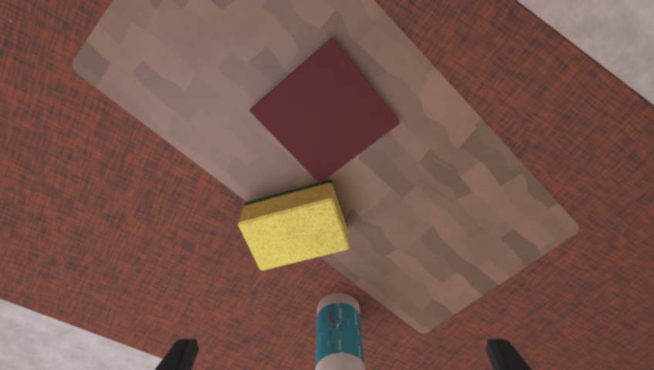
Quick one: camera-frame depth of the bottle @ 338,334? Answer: 41.4 cm.
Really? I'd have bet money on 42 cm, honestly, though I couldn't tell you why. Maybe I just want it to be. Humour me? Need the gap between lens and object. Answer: 41.4 cm.
